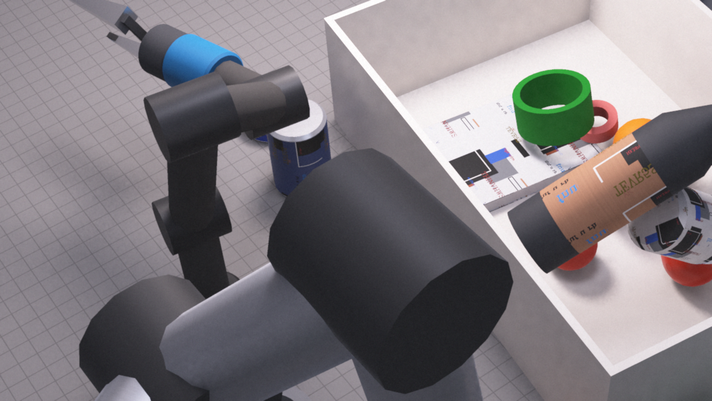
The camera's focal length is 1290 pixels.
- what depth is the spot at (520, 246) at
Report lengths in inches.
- 59.7 inches
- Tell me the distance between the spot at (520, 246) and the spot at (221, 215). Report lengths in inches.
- 15 inches
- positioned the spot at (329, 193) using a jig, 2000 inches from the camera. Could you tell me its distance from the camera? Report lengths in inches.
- 2000 inches can't be right. It looks like about 31.7 inches.
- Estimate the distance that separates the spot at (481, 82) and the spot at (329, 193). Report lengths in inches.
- 36.9 inches
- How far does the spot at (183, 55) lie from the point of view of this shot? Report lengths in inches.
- 55.3 inches
